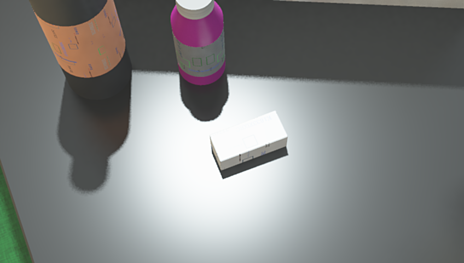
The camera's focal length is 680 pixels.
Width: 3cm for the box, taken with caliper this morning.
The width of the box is 3cm.
